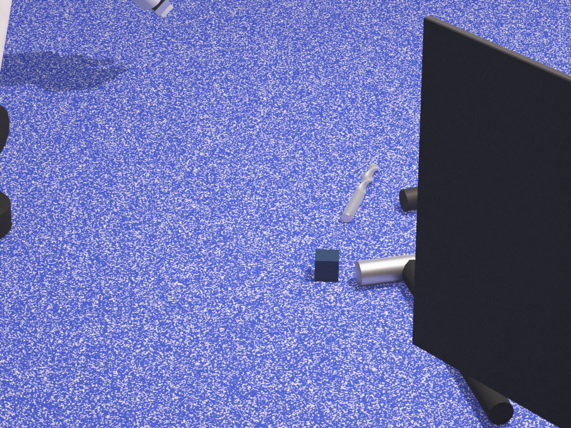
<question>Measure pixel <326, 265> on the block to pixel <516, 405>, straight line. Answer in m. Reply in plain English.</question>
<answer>0.29 metres or so.</answer>
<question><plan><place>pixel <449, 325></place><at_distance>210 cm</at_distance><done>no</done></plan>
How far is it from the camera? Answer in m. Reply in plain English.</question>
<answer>Maybe 2.03 metres.</answer>
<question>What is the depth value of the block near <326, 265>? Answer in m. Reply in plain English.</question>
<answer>2.34 metres from the camera.</answer>
